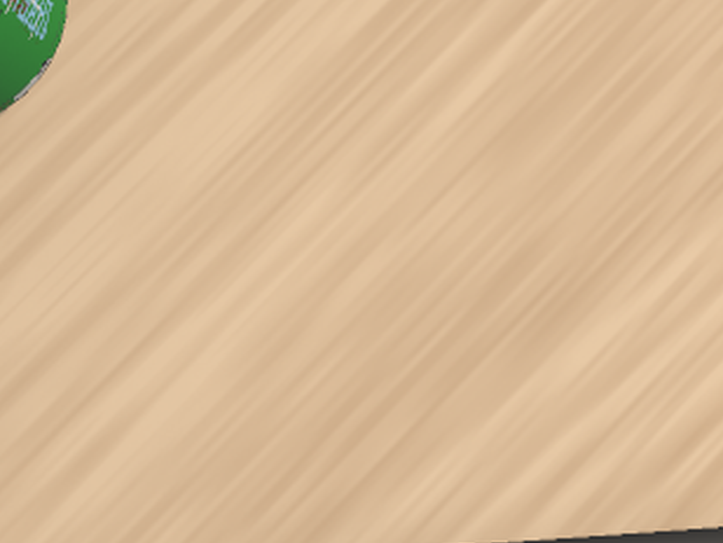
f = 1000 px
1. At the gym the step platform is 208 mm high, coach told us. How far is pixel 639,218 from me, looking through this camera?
210 mm.
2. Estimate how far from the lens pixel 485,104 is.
208 mm.
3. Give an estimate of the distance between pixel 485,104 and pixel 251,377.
74 mm.
